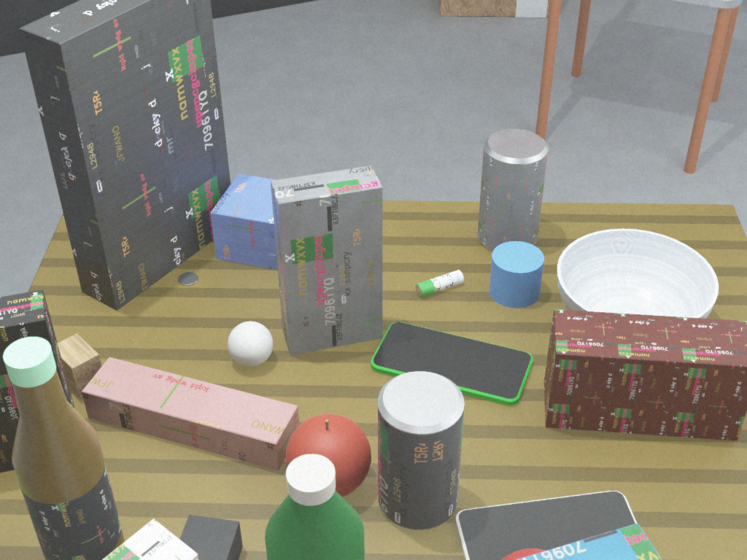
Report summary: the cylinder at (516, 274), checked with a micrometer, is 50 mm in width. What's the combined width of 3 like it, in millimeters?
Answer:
150
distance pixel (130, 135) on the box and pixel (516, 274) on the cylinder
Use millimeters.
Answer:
395
